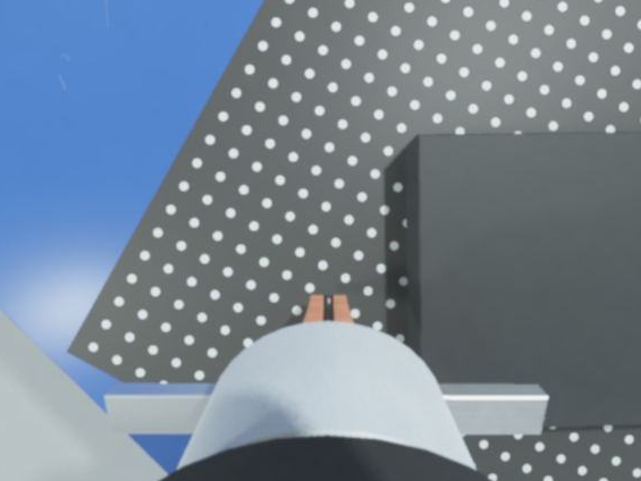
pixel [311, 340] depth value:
3 in
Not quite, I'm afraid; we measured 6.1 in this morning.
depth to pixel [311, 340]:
6.1 in
